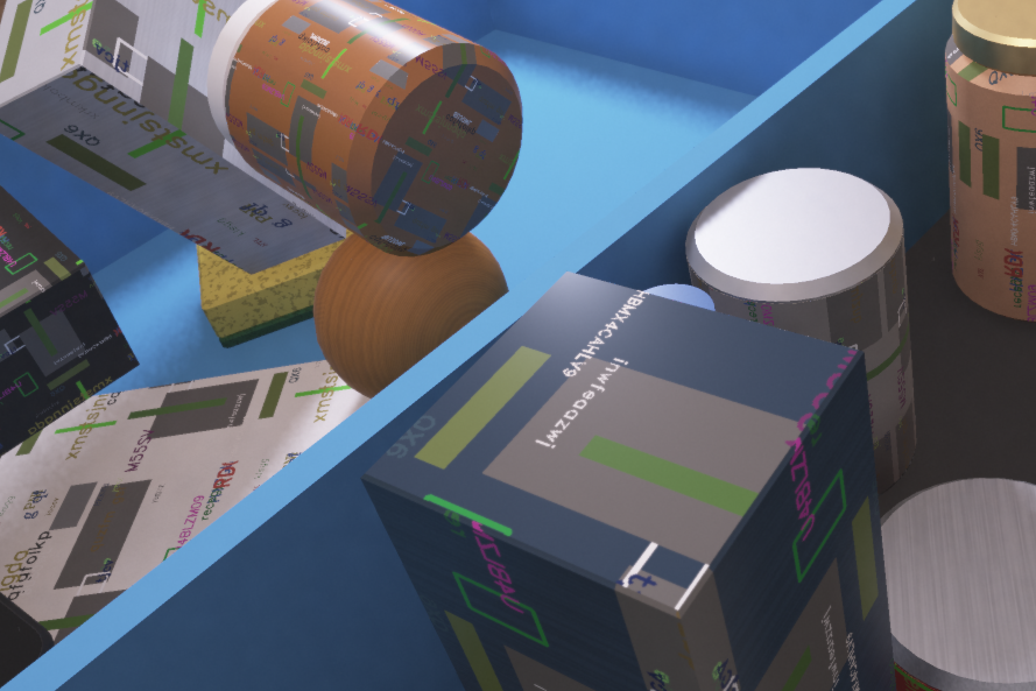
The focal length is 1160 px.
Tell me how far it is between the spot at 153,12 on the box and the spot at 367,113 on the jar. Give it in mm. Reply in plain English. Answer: ~142 millimetres
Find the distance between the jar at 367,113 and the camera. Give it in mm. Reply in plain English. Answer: It's about 404 millimetres away.
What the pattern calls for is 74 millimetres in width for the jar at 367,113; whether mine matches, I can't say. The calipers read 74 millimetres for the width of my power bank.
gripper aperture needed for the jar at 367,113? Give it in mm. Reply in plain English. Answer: Approximately 81 millimetres.
